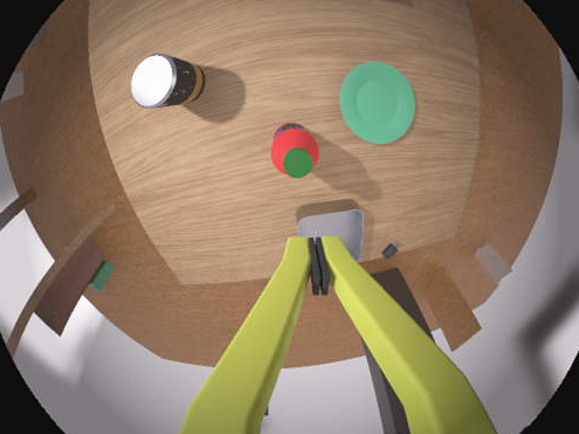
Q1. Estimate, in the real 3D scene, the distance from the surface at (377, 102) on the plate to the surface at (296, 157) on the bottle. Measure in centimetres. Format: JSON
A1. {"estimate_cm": 21.8}

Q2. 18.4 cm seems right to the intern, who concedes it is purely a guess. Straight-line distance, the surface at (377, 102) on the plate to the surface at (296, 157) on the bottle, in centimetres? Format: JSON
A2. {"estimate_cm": 21.8}

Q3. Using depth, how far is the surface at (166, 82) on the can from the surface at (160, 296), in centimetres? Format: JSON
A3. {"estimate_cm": 235.1}

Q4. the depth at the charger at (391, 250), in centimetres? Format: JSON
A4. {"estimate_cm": 43.8}

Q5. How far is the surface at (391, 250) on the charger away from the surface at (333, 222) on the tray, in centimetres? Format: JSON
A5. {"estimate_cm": 17.7}

